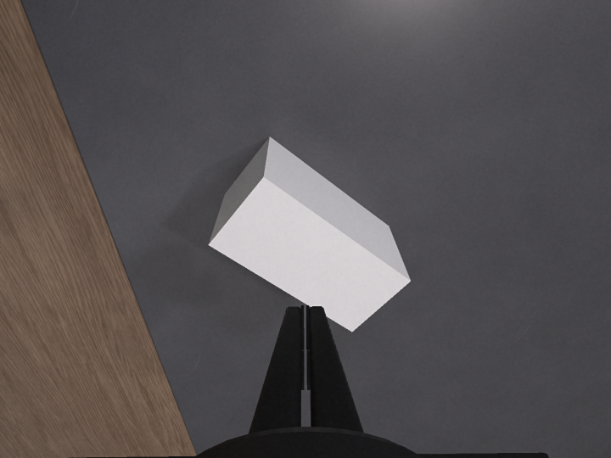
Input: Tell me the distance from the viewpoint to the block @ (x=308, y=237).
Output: 0.164 metres.
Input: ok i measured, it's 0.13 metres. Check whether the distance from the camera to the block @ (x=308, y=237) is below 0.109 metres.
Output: No.
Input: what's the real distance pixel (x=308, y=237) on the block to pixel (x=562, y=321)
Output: 0.15 metres.
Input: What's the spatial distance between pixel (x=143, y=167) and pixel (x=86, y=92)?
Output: 0.031 metres.
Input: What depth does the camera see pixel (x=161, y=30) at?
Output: 0.133 metres.
